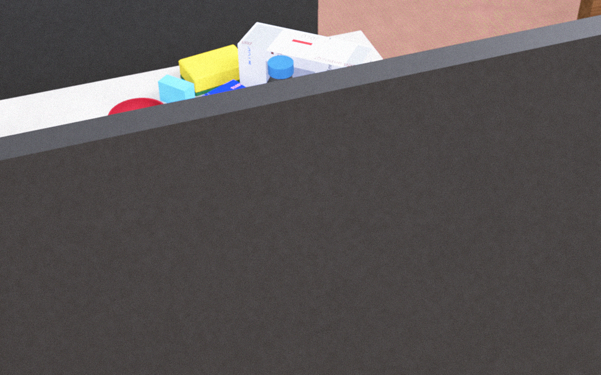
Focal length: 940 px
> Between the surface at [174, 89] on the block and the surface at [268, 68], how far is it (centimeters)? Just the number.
30.8
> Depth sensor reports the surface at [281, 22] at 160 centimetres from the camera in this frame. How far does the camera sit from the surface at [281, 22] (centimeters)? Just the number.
160
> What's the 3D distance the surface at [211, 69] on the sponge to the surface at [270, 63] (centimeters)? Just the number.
30.2
